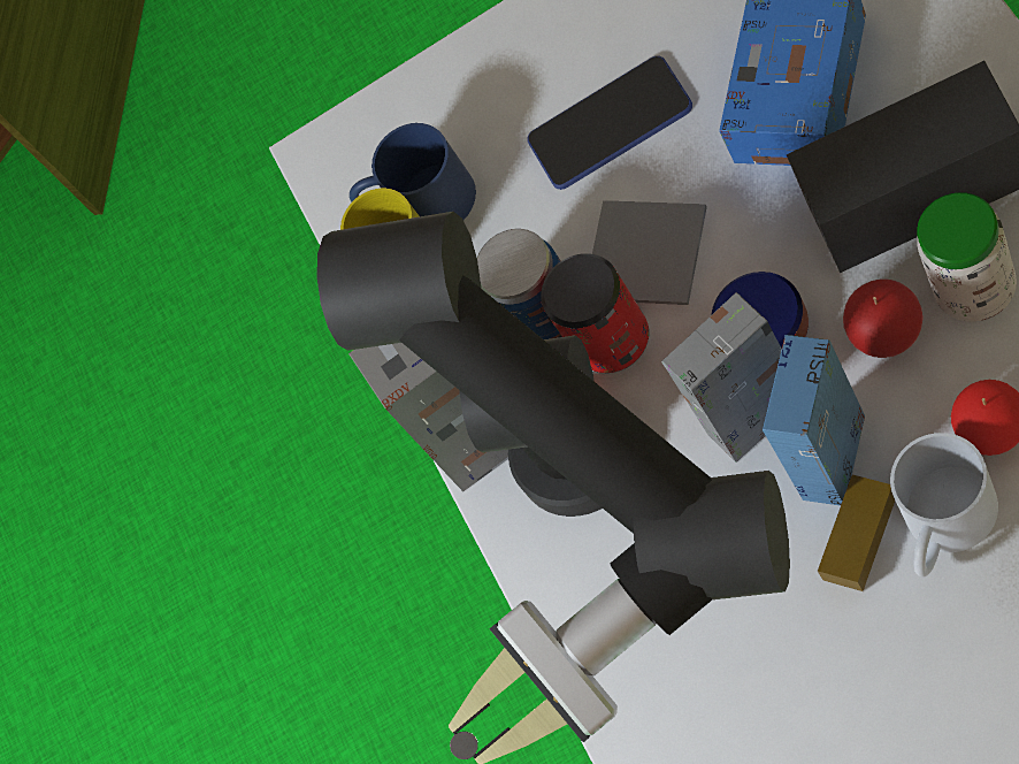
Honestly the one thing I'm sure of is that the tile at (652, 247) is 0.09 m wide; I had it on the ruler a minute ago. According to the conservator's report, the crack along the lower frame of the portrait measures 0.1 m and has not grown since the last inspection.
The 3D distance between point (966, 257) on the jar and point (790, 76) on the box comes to 0.25 m.
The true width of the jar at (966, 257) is 0.06 m.
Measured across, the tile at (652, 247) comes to 0.09 m.
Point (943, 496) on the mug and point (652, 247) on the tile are 0.34 m apart.
